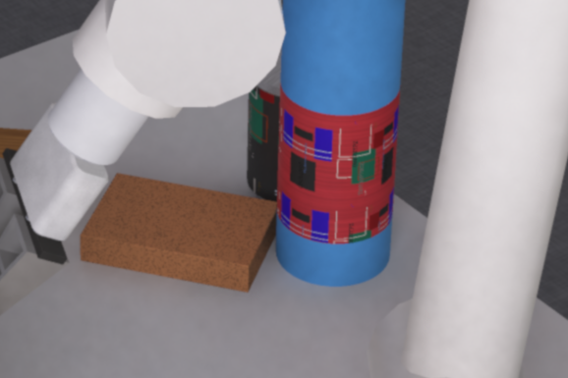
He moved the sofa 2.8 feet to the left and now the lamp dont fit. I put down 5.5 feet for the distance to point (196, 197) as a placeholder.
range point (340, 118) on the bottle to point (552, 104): 1.3 feet.
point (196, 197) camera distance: 6.7 feet.
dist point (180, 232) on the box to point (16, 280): 1.4 feet.
